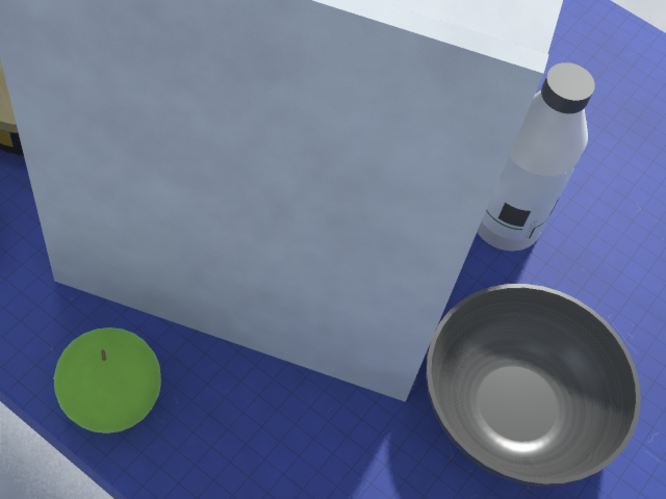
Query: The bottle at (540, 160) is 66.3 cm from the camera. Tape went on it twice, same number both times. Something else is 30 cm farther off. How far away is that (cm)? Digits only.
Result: 96.3
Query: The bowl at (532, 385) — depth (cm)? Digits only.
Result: 69.6
